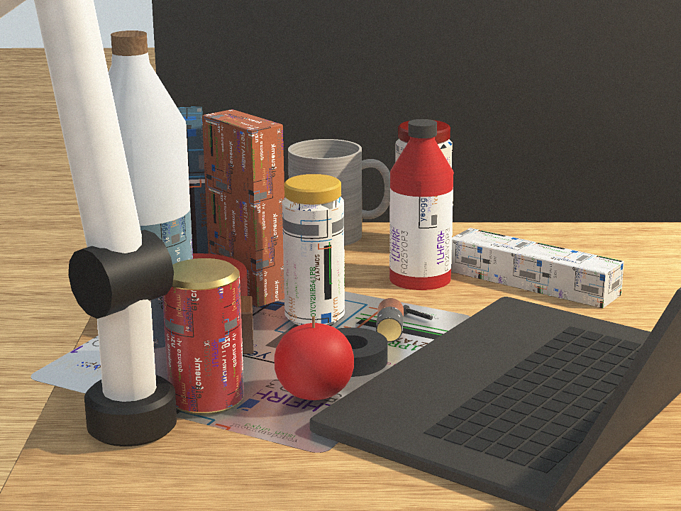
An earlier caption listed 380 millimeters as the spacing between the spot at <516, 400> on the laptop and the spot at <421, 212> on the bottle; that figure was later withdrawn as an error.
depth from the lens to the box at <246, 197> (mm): 1285
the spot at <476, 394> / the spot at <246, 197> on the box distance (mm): 334
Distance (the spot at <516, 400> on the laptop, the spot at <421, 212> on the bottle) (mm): 301
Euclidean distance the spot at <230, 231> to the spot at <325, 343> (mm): 272
